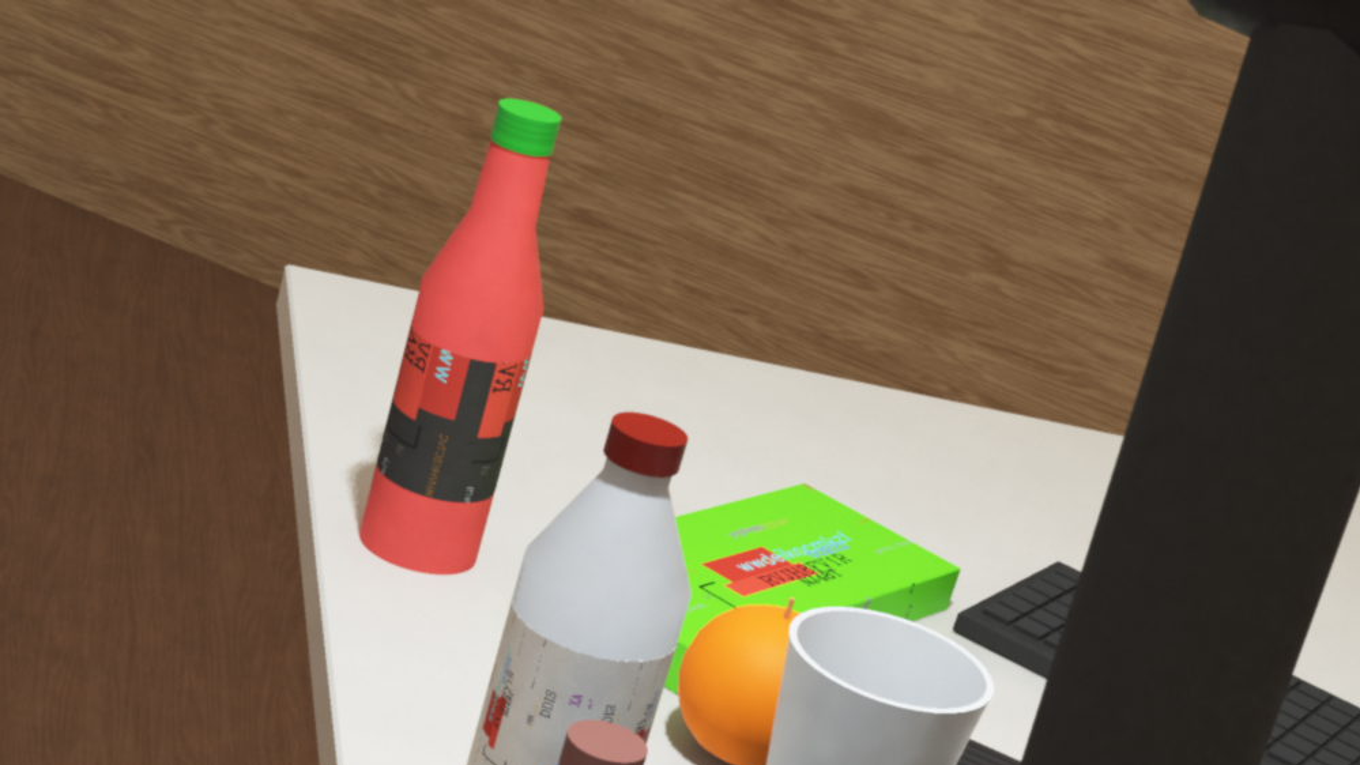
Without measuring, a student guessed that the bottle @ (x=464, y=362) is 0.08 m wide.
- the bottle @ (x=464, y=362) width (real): 0.06 m
